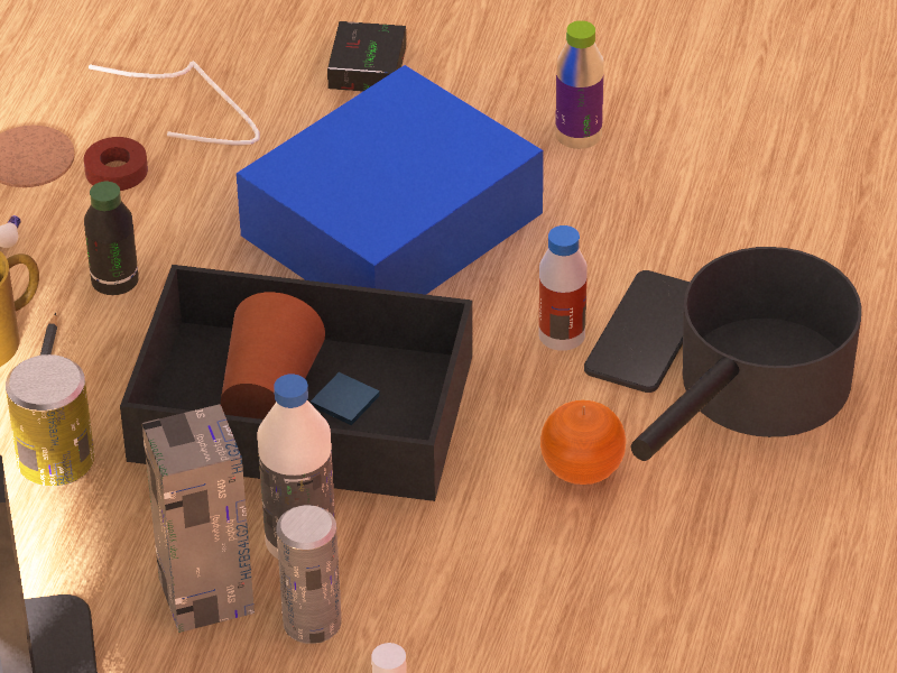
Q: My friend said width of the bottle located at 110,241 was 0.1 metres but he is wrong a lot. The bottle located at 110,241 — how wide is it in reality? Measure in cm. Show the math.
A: Depth ~ 315.6 cm
Opposite edges: (87, 240), (134, 235)
Size in pixels = sqrt((134 - 87)**2 + (240 - 235)**2) = 47 px
Focal length ~ 3170 px
True size = depth * size in pixels / focal length = 315.6 * 47 / 3170 = 4.7 cm
